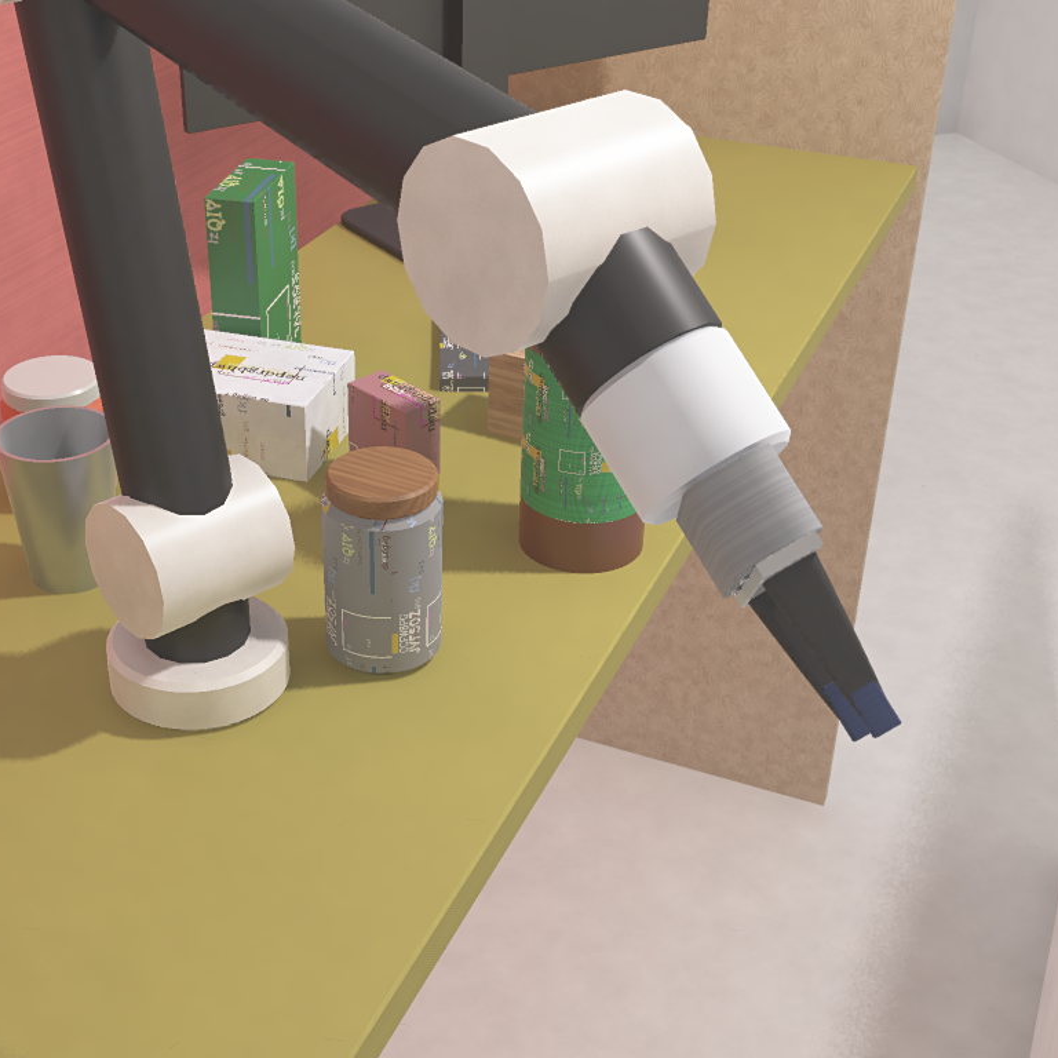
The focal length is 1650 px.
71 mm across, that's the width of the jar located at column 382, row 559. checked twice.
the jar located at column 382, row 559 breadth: 71 mm.
